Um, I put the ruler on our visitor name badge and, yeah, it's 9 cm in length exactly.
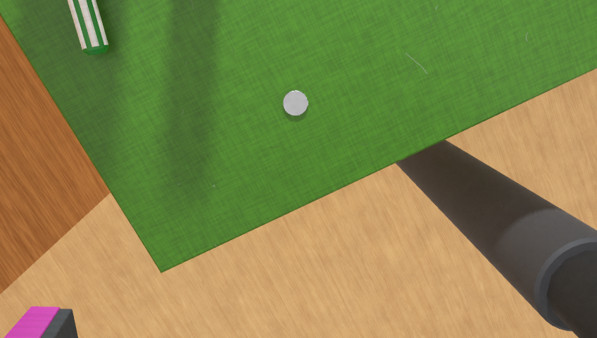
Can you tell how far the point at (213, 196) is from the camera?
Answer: 39.7 cm.
